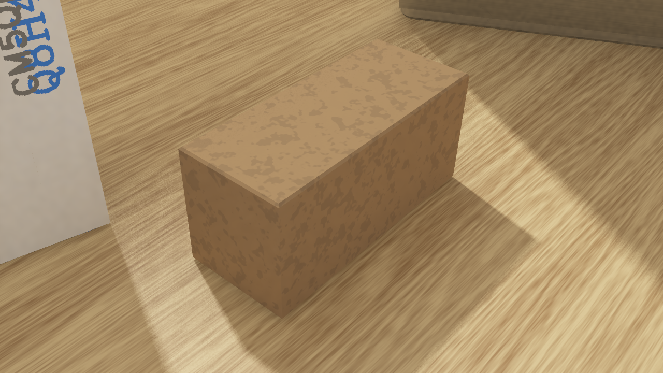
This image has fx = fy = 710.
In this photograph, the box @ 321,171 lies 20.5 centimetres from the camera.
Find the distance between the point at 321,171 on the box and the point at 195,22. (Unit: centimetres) Straight line: 21.3 centimetres.
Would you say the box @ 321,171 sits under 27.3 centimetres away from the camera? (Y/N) Y
